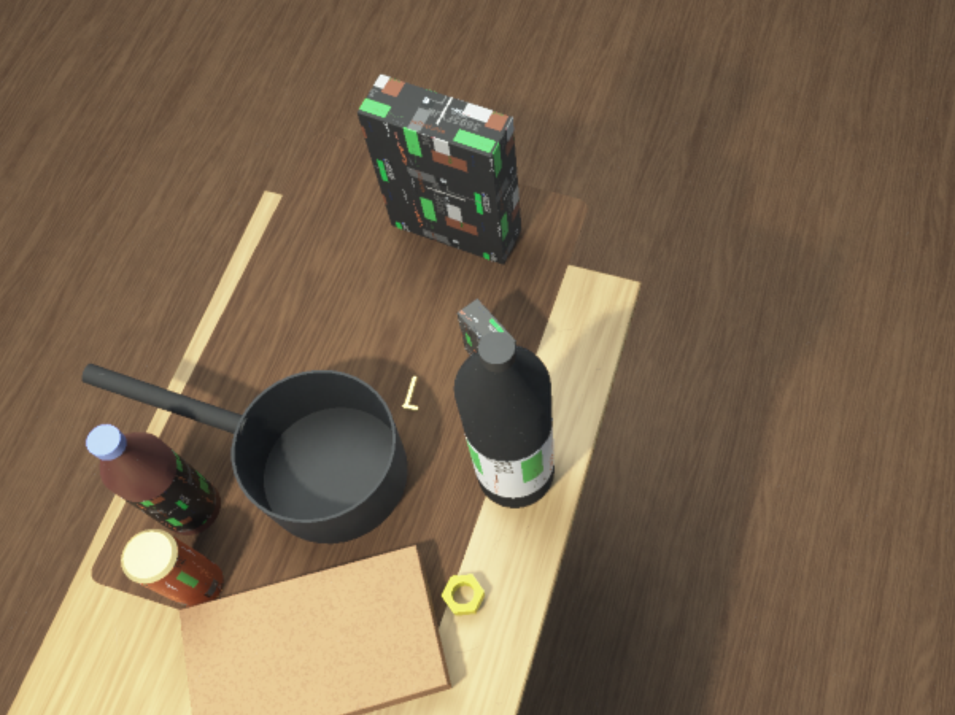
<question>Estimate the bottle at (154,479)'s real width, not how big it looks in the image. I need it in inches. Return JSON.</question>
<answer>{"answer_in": 2.5}</answer>
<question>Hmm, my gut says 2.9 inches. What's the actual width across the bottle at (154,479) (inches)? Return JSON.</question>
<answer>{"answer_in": 2.5}</answer>
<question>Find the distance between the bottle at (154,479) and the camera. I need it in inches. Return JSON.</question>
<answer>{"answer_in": 34.3}</answer>
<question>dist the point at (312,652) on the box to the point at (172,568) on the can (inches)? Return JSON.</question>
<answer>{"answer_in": 6.3}</answer>
